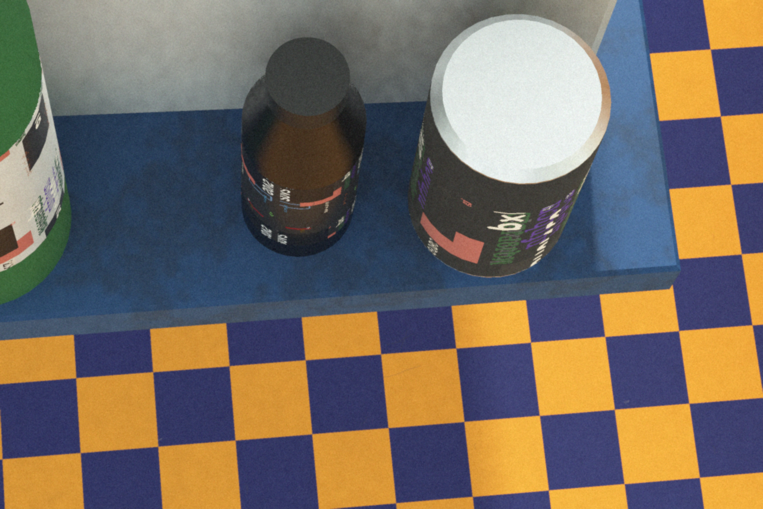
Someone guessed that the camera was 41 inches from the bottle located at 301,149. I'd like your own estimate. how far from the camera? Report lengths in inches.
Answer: 32.5 inches
